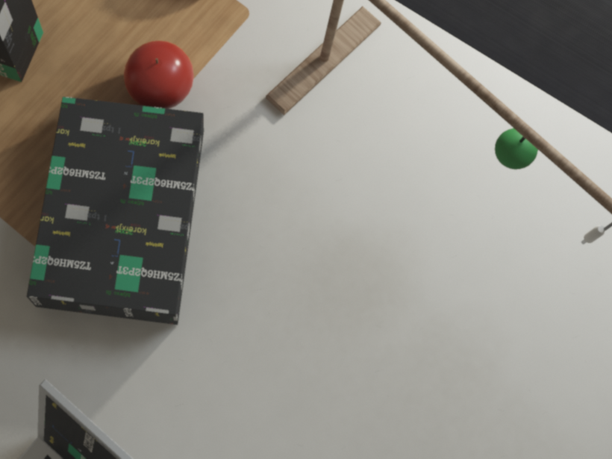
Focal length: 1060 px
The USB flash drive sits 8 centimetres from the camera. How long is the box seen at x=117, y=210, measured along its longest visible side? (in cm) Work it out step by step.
Distance ≈ 112.0 cm
Edge pixels: (101, 315), (130, 105)
Span in the image = √((130 − 101)² + (315 − 105)²) = 212 px
True span = distance × span in the image ÷ focal length = 112.0 × 212 ÷ 1060 = 22.4 cm
